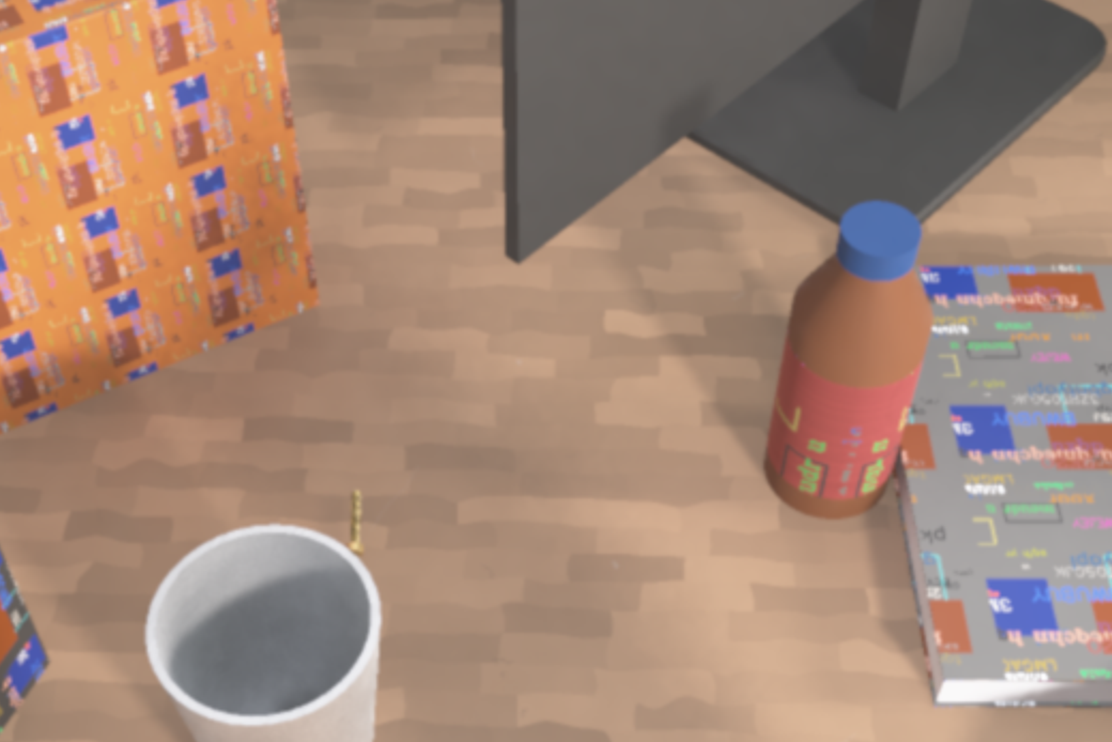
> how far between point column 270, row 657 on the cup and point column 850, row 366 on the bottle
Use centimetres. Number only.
25.1
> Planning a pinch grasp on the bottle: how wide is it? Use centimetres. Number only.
5.3
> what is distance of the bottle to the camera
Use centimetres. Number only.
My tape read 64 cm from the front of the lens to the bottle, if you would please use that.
64
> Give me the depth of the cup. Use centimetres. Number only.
63.4
